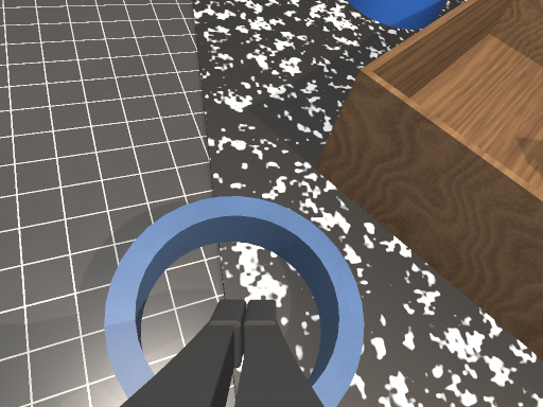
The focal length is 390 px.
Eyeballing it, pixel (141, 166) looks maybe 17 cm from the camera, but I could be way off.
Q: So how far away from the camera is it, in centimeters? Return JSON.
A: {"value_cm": 20.4}
